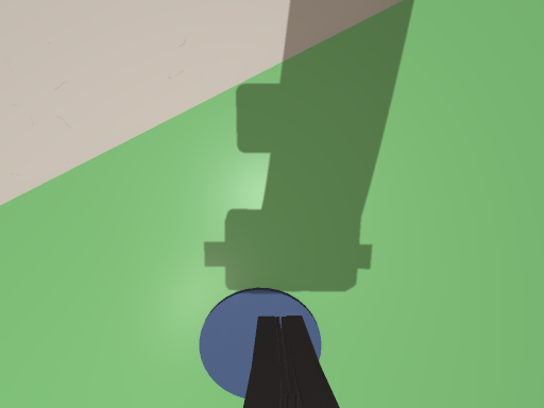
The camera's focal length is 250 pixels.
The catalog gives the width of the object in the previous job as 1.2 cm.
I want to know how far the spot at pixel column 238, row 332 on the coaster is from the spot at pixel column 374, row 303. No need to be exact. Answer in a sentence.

As the crow flies, the spot at pixel column 238, row 332 on the coaster to the spot at pixel column 374, row 303 is 11 cm.

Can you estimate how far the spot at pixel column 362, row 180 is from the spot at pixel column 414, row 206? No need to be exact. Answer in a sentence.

The direct distance between the spot at pixel column 414, row 206 and the spot at pixel column 362, row 180 works out to 5 cm.

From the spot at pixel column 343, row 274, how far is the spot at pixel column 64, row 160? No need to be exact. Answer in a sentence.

Between the spot at pixel column 343, row 274 and the spot at pixel column 64, row 160, the distance is 23 cm.

